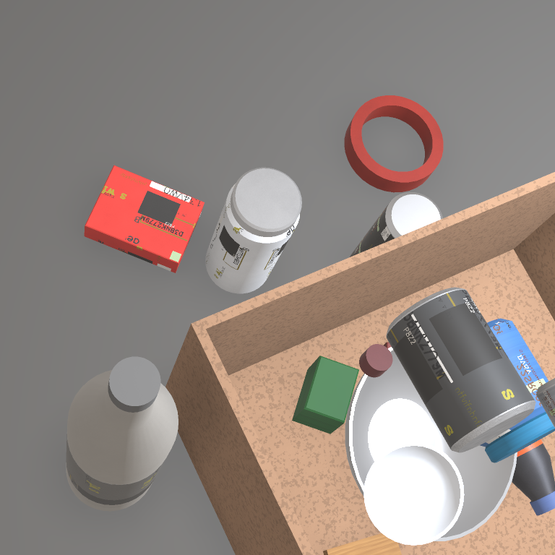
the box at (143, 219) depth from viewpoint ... 91.3 centimeters
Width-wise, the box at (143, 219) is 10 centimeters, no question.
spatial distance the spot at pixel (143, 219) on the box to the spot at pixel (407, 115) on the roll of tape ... 33.2 centimeters
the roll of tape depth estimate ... 112.3 centimeters
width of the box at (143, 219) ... 10 centimeters
